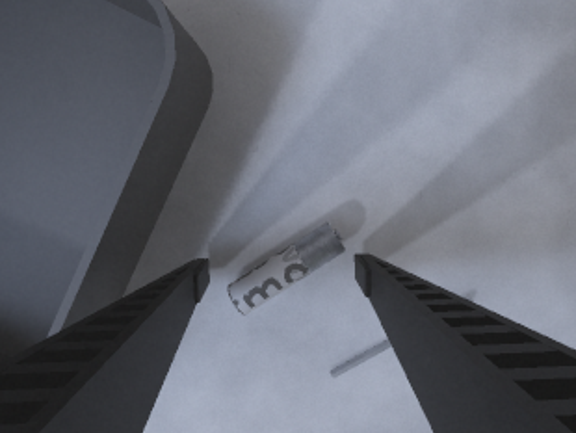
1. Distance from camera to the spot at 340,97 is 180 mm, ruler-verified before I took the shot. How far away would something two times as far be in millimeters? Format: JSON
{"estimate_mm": 360}
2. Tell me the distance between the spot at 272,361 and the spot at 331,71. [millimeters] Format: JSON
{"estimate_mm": 151}
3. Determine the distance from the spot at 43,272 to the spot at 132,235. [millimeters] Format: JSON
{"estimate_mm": 66}
